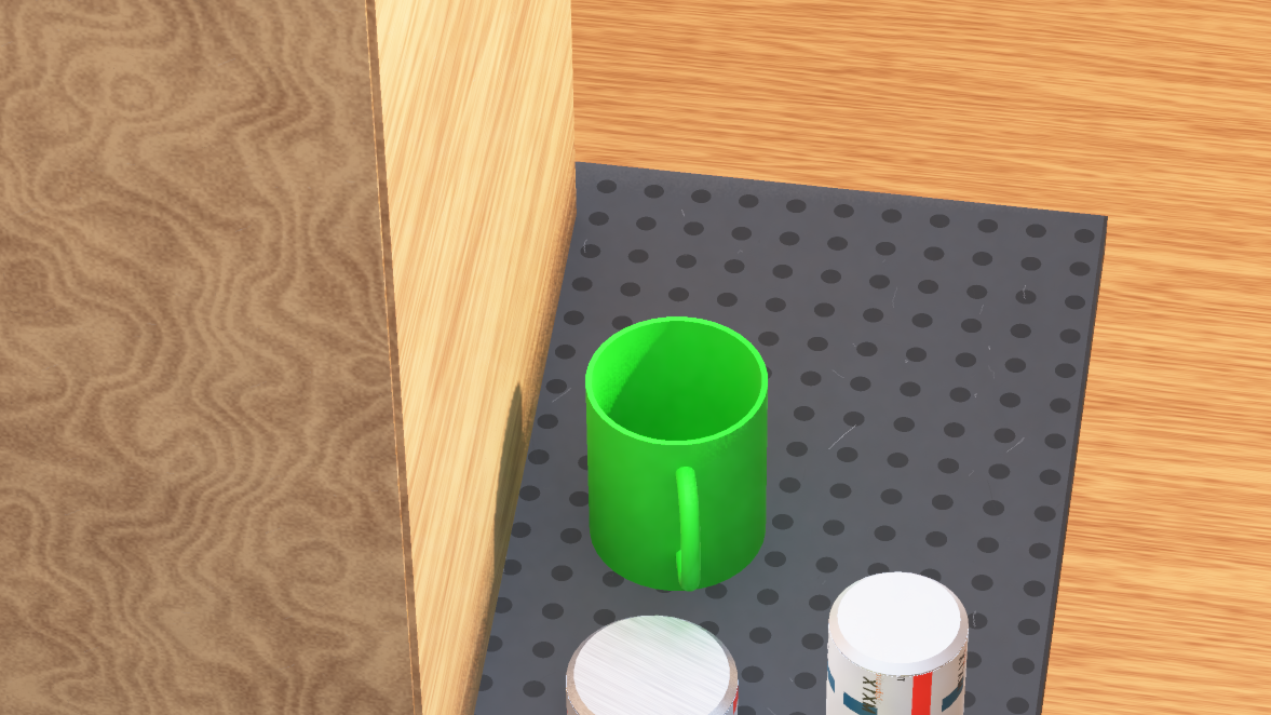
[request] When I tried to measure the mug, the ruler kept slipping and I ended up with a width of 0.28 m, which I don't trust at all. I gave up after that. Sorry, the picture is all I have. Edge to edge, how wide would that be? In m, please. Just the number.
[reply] 0.09
